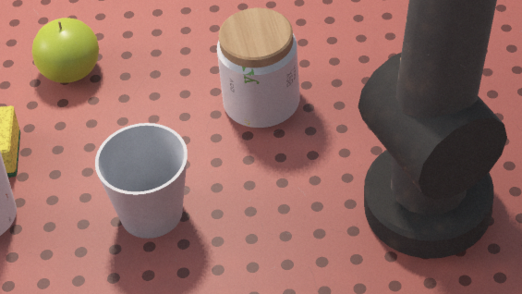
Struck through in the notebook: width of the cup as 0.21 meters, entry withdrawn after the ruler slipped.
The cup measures 0.09 meters across.
